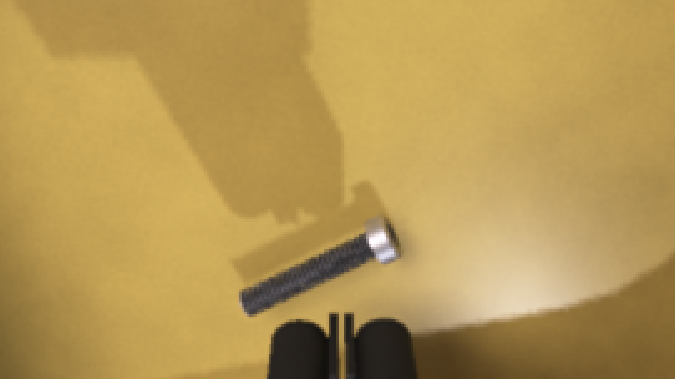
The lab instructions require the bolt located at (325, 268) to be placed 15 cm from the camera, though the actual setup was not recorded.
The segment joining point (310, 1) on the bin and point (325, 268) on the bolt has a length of 5 cm.
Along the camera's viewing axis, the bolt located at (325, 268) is 13 cm out.
